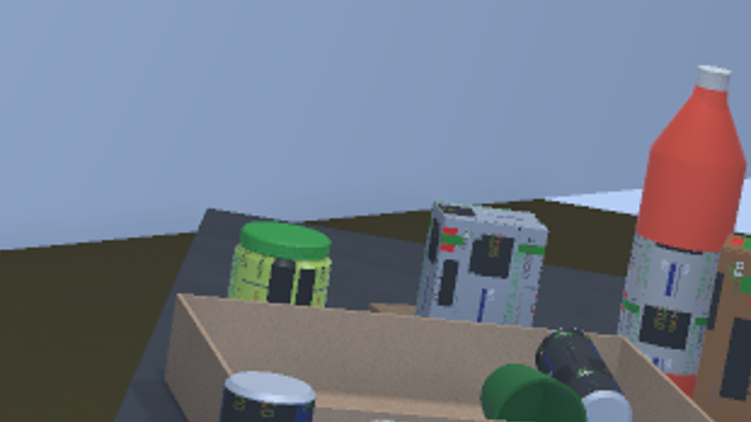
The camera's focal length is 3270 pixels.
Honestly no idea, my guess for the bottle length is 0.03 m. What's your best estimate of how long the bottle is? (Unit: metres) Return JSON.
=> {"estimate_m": 0.27}
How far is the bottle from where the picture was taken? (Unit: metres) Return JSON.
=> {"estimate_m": 2.9}
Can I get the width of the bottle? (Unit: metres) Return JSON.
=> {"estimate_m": 0.08}
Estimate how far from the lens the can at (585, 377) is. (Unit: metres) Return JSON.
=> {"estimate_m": 2.73}
